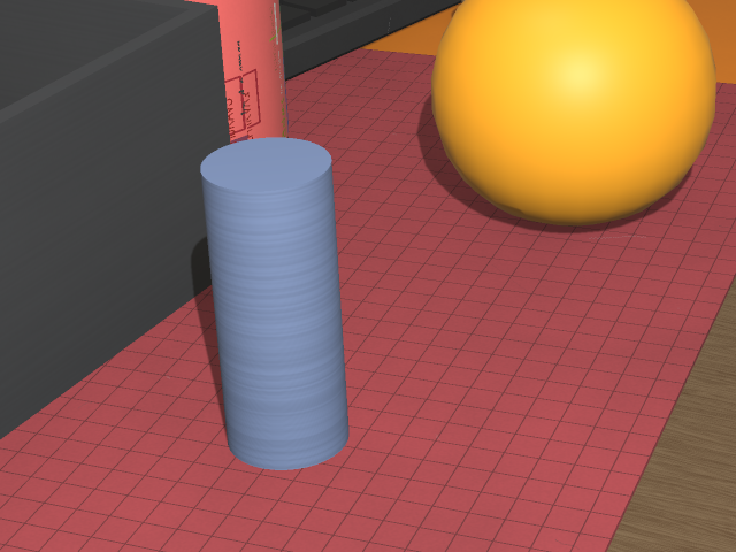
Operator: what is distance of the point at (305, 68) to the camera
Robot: Approximately 64.2 centimeters
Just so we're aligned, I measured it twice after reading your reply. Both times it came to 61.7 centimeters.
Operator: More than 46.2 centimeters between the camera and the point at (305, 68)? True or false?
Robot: True
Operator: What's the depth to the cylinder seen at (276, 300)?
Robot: Approximately 39 centimeters
